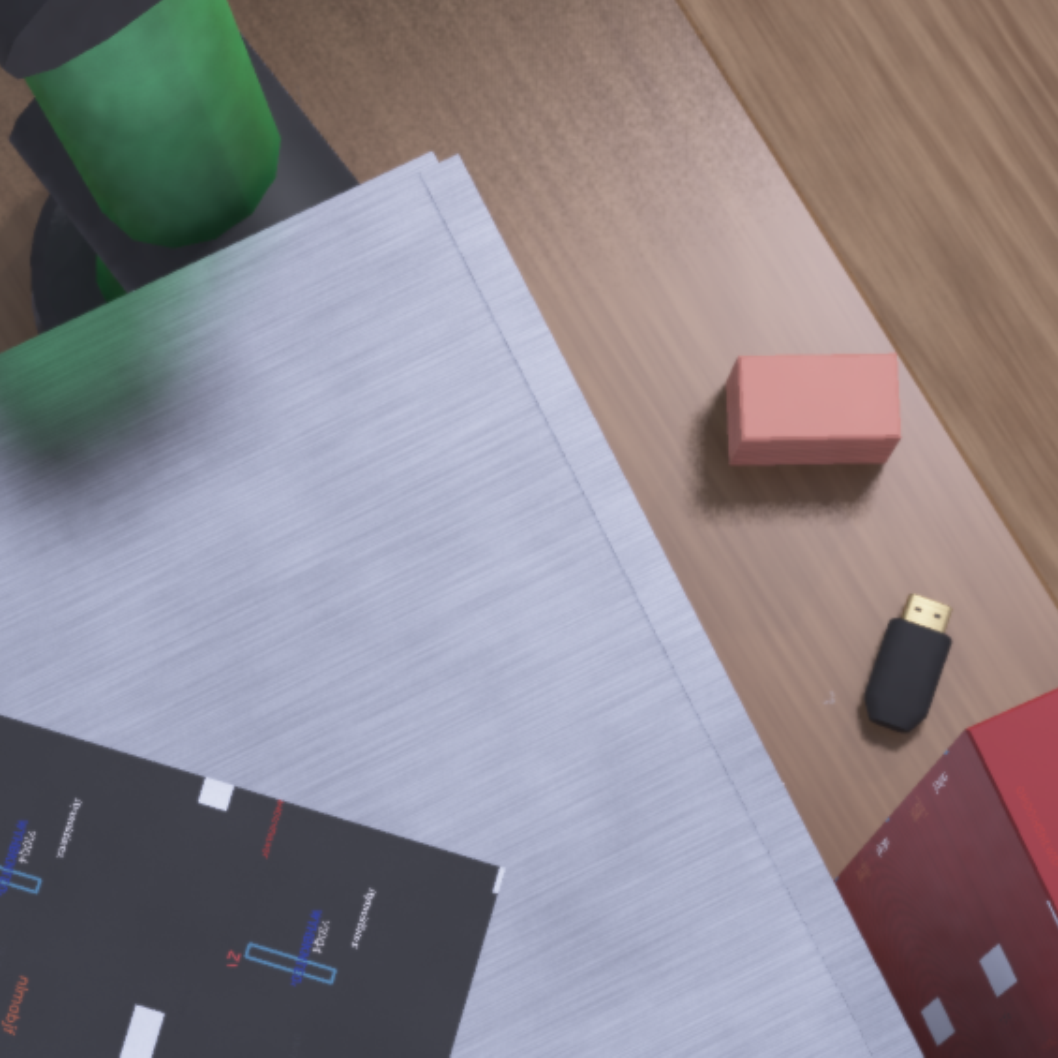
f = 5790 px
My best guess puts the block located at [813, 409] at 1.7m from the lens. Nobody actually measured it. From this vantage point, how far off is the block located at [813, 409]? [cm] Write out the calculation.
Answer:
Real size ≈ 3.2 cm
Edges: (812, 354), (814, 463)
Size in the image = √((814 − 812)² + (463 − 354)²) = 109 px
Distance from the camera = focal length × real size / size in the image = 5790 × 3.2 / 109 = 170.0 cm
